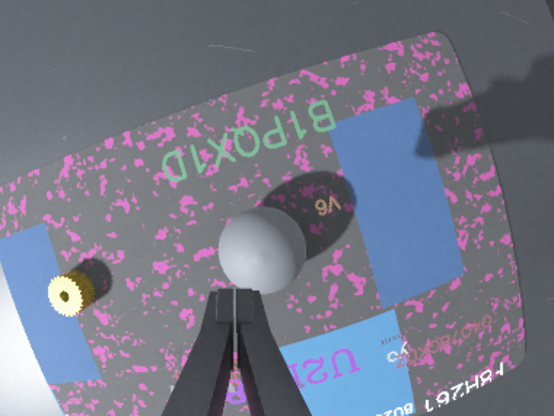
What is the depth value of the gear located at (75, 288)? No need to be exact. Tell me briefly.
Its depth is about 0.22 meters.
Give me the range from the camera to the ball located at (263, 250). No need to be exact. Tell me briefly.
Roughly 0.19 meters.
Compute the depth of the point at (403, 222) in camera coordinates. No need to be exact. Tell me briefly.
Looks like 0.24 meters.
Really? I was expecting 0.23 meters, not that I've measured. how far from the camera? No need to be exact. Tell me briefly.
Maybe 0.24 meters.
